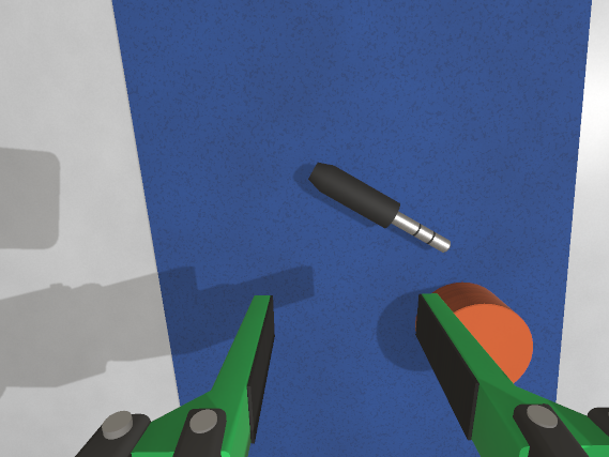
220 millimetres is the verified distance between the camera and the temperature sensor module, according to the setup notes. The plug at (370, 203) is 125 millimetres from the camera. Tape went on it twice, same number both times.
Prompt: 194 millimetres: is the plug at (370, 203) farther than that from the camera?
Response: No.

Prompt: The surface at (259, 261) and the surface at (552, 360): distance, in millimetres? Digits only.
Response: 137

